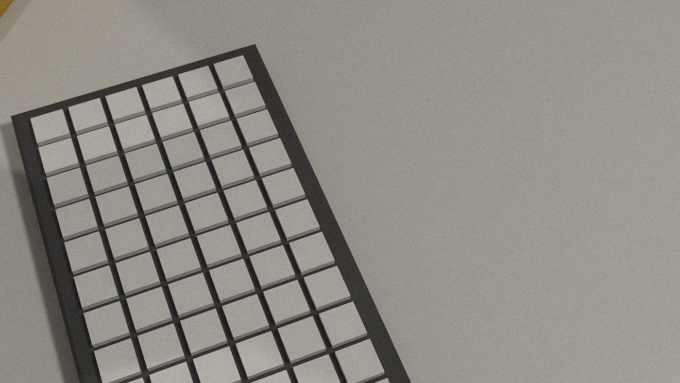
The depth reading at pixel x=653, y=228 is 45 cm.
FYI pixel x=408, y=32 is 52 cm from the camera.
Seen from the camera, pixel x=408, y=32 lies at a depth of 52 cm.
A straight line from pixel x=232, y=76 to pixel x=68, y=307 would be 14 cm long.
